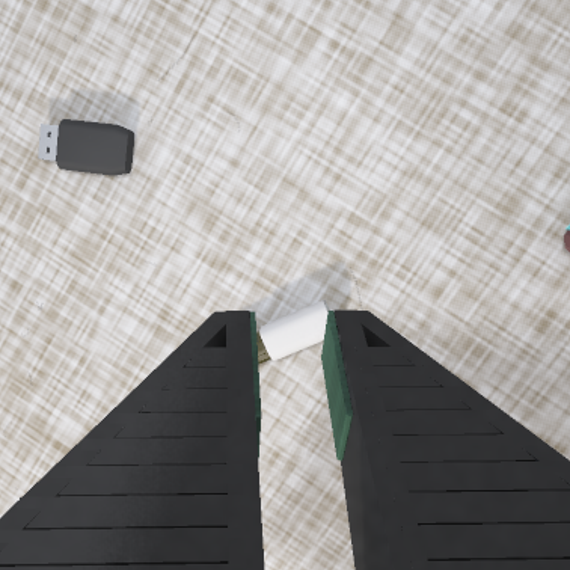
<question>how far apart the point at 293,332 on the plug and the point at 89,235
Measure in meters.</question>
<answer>0.095 metres</answer>
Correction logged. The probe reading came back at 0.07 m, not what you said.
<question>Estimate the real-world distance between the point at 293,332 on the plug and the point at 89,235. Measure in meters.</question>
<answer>0.07 metres</answer>
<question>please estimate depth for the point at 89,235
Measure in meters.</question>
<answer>0.194 metres</answer>
